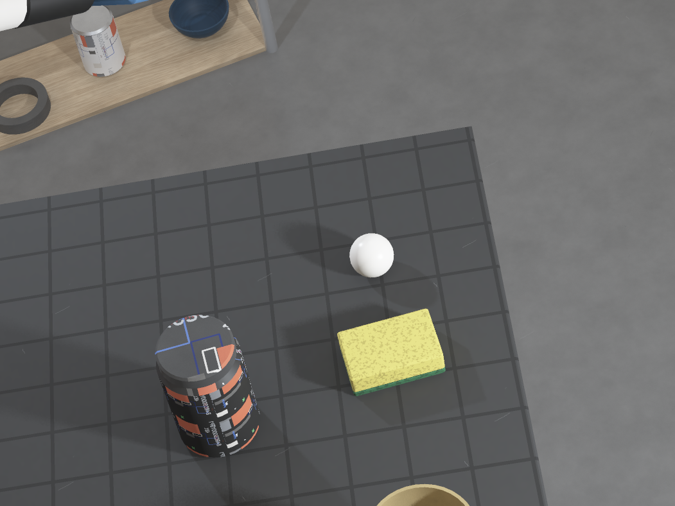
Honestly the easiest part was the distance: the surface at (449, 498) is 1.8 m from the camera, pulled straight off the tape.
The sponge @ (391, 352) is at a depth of 2 m.
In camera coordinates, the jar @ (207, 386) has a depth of 1.9 m.
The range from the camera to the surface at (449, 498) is 1.8 m.
